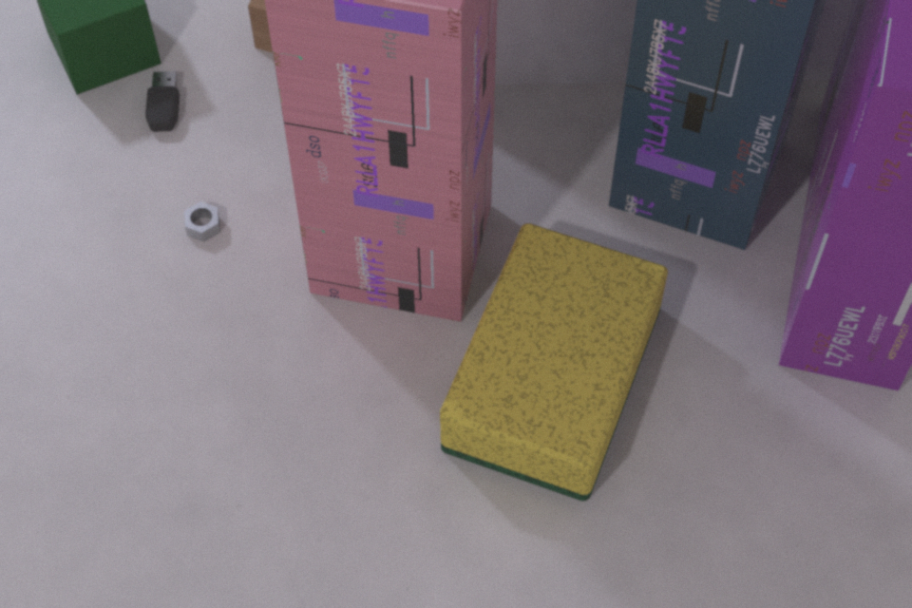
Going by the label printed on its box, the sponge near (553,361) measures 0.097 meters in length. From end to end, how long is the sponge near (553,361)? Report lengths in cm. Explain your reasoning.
True span = 9.7 cm (from the question)
There's nothing to calculate: the length is 9.7 cm.
